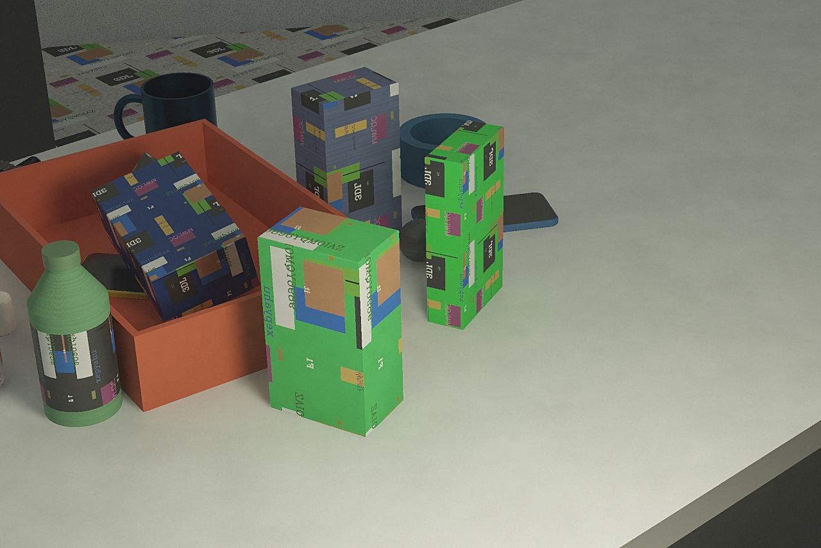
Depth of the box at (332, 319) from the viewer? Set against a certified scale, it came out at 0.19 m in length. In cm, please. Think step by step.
Physical size = 19.0 cm (given)
Edges: (327, 213), (333, 426)
Size in pixels = sqrt((333 - 327)**2 + (426 - 213)**2) = 213 px
Focal length ~ 1500 px
Distance = focal length * physical size / size in pixels = 1500 * 19.0 / 213 = 133.8 cm
